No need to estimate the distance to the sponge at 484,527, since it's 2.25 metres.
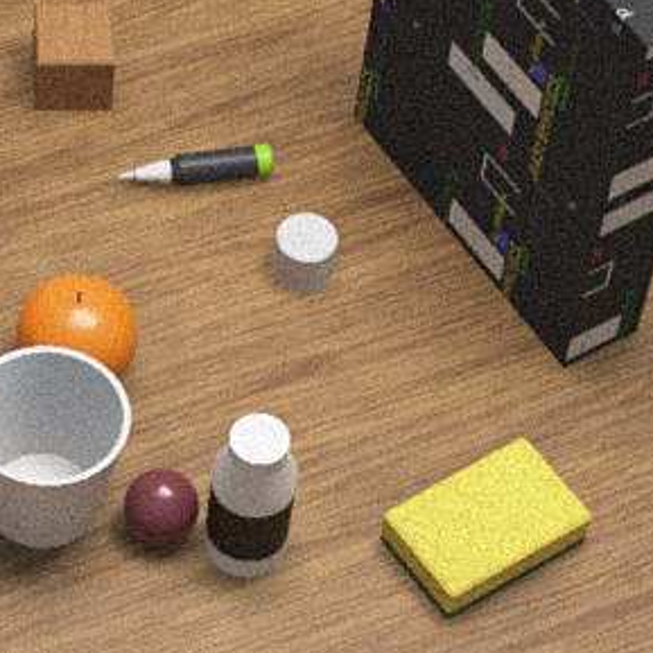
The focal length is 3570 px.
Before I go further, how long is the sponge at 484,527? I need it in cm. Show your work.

Distance from the camera ≈ 225.0 cm, as given
Opposite edges: (407, 572), (562, 483)
Apparent size = √((562 − 407)² + (572 − 483)²) = 179 px
True size = distance from the camera × apparent size ÷ focal length = 225.0 × 179 ÷ 3570 = 11.3 cm
